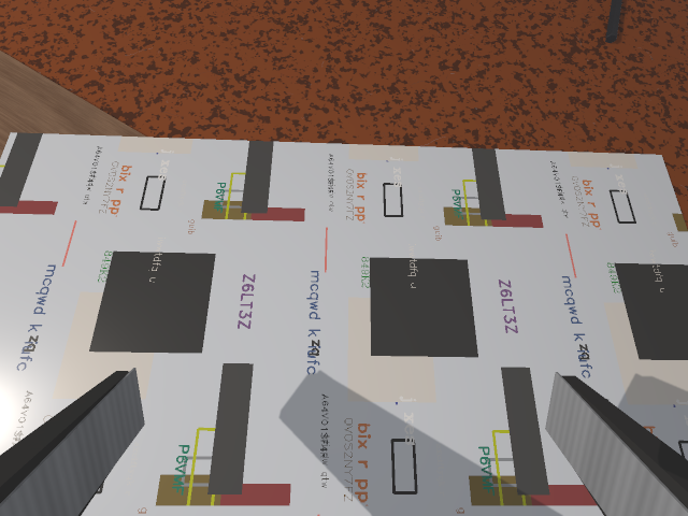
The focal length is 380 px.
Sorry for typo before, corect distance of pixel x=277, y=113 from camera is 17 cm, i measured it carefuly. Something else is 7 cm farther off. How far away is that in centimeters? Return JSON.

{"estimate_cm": 24}

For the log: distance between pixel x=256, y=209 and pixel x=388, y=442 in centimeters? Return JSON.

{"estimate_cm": 9.7}

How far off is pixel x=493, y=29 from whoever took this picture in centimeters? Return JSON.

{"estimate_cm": 19.5}

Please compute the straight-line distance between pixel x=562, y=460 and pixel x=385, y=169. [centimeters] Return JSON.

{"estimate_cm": 12.1}

